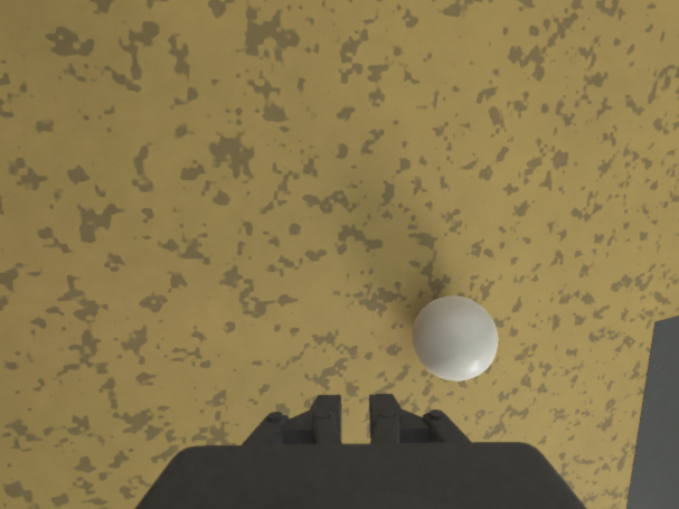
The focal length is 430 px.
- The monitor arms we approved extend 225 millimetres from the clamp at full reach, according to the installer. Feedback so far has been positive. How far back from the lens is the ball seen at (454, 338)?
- 199 millimetres
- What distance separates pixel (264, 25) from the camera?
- 177 millimetres
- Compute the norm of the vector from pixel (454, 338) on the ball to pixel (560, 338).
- 113 millimetres
